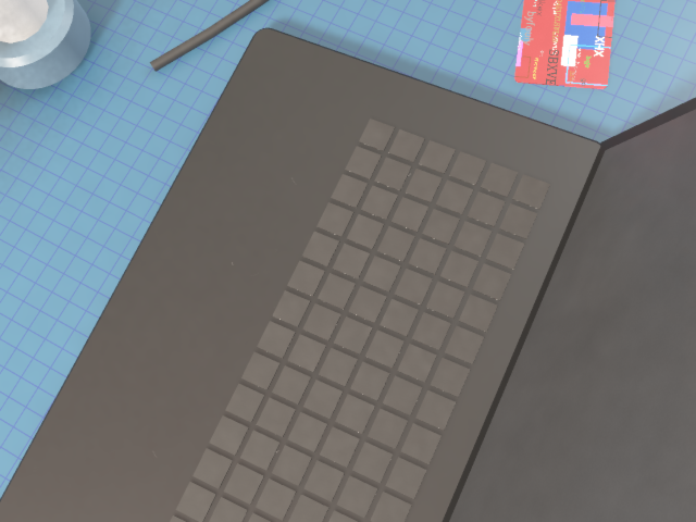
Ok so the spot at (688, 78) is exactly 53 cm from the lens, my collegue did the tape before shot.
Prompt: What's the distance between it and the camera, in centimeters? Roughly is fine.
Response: 53

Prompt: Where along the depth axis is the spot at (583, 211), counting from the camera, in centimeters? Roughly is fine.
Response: 49

